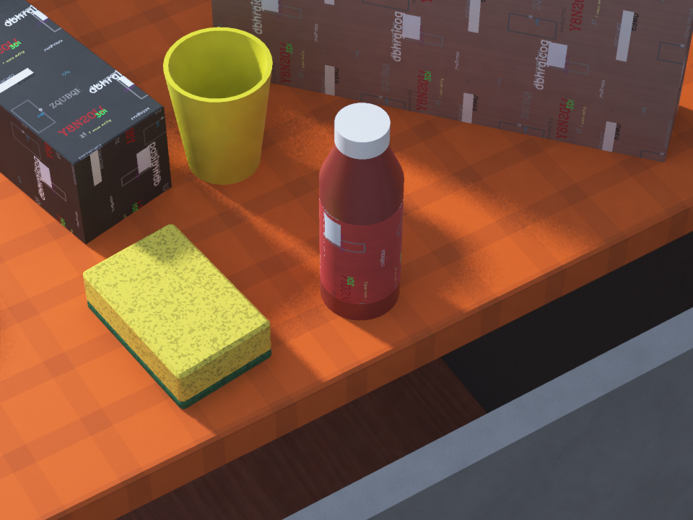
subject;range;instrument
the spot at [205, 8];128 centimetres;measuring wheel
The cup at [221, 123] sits 112 centimetres from the camera.
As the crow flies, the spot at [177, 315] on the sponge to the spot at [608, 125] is 31 centimetres.
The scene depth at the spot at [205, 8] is 128 centimetres.
